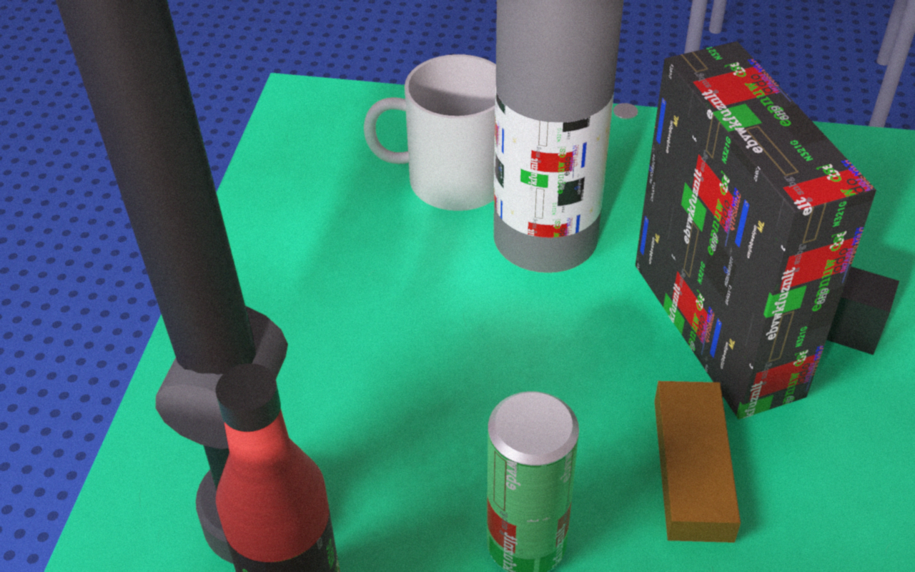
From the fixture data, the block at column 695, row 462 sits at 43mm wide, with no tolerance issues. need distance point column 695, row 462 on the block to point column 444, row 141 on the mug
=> Approx. 299mm
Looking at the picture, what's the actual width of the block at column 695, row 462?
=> 43mm
